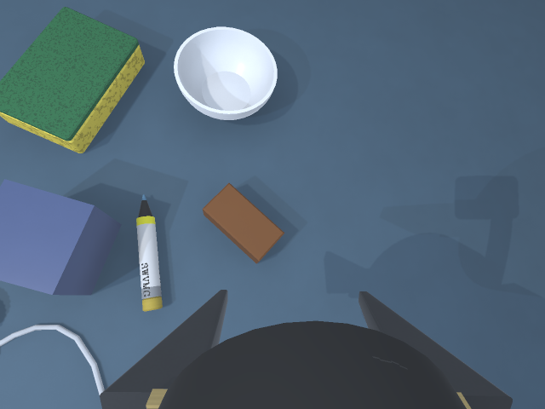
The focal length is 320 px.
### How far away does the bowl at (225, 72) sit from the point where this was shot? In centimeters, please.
31.7 cm

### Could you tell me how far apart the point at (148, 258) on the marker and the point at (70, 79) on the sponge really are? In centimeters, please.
16.2 cm

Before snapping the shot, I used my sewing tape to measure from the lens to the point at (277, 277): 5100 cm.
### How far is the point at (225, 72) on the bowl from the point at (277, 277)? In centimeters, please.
20.5 cm

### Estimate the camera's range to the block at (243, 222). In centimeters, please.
25.7 cm

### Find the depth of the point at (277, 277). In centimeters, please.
It looks closer to 27.3 cm, so I'd double-check that 5100 cm.

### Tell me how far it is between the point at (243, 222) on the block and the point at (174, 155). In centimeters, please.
9.5 cm

